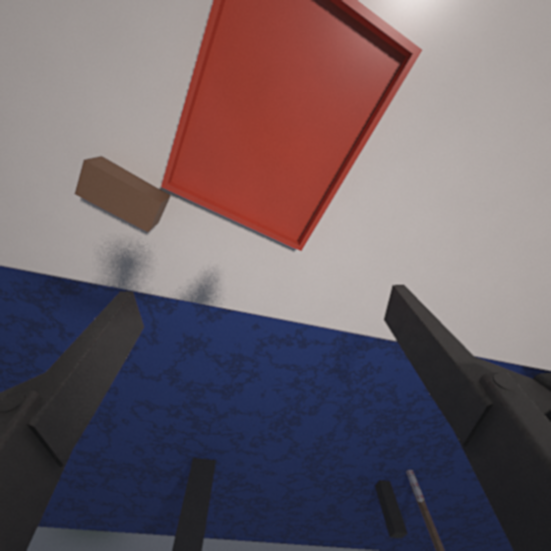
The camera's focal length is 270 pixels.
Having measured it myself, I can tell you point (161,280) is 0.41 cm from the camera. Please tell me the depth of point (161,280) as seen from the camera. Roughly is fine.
Roughly 0.41 m. The 0.41 cm figure must have the wrong number or unit.
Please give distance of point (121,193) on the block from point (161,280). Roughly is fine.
Approximately 0.14 m.
